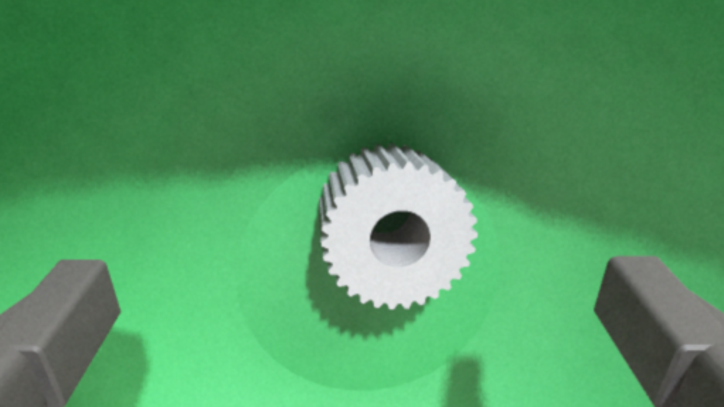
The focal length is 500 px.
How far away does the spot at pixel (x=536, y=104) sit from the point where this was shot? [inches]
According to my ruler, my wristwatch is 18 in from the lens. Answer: 5 in
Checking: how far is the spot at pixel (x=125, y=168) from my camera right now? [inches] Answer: 4 in
